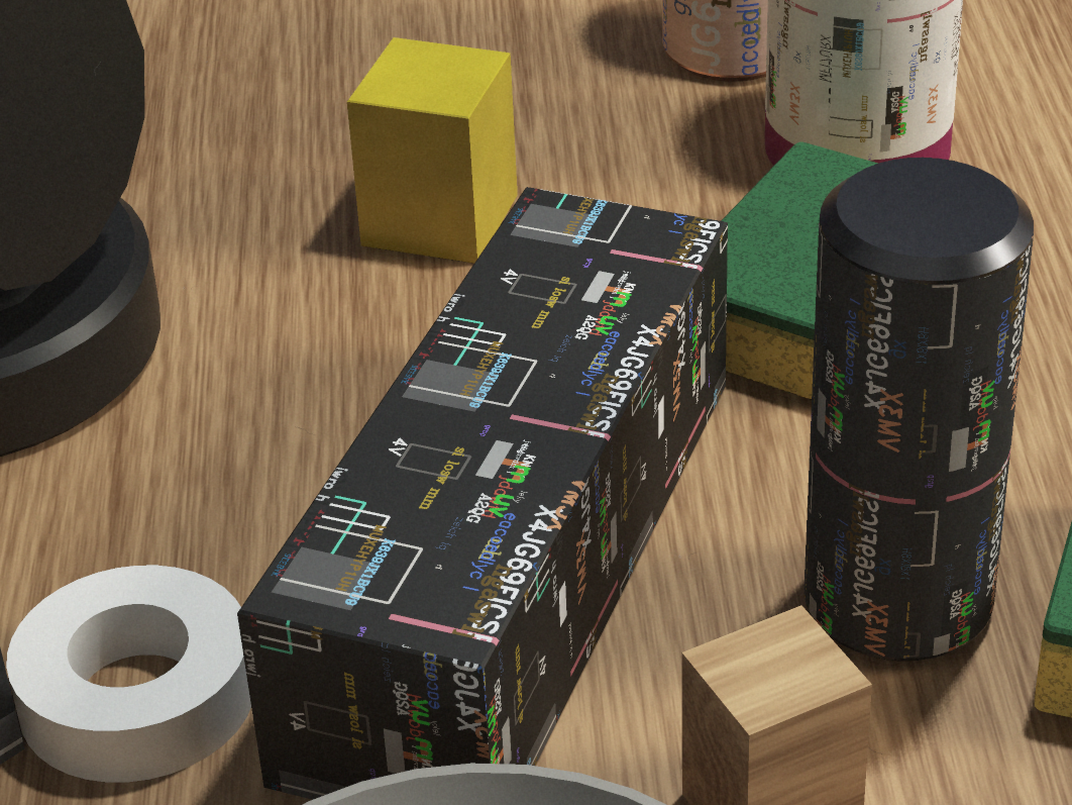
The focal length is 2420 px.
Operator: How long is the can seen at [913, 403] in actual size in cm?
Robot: 13.8 cm
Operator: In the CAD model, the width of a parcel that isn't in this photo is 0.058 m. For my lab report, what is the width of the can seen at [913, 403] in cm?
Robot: 5.2 cm
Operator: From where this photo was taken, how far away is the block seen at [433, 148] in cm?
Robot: 79.3 cm
